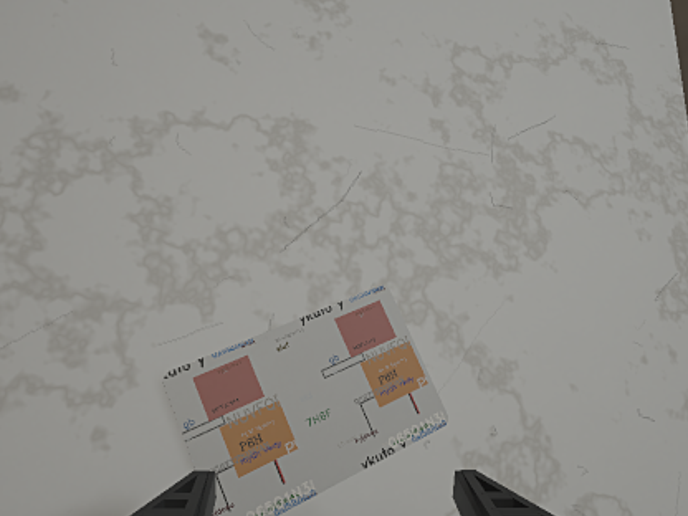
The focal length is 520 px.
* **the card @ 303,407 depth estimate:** 17.2 centimetres.
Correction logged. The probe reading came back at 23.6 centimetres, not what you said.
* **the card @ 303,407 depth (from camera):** 23.6 centimetres.
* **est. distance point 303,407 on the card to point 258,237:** 8.3 centimetres.
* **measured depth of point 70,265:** 22.1 centimetres.
